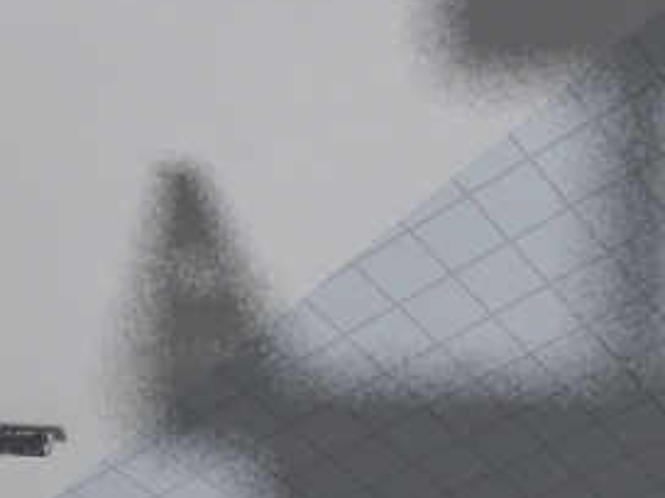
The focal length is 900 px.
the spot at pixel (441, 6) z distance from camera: 0.14 m
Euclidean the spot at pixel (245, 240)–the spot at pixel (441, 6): 0.06 m
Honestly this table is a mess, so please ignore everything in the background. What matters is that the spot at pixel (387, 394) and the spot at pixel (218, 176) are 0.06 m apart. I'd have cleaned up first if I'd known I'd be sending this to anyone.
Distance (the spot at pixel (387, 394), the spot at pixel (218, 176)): 0.06 m
